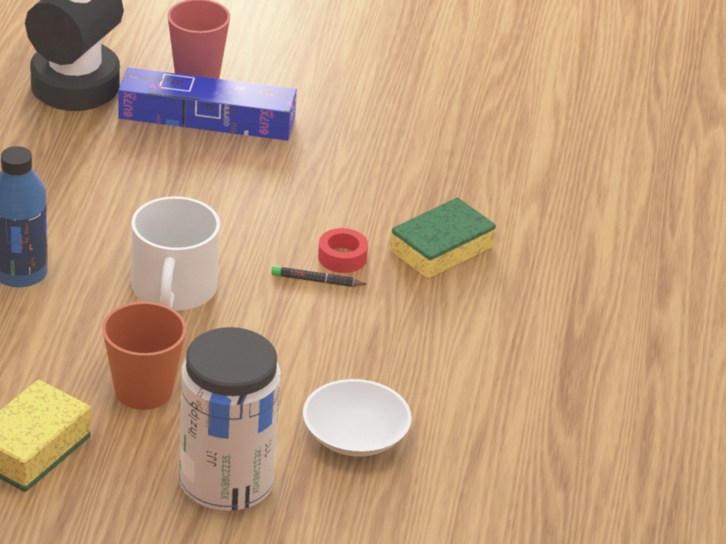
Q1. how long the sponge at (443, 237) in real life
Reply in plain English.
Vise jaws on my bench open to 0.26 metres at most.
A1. It measures roughly 0.1 metres.

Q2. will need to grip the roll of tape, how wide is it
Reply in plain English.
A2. roughly 0.05 metres

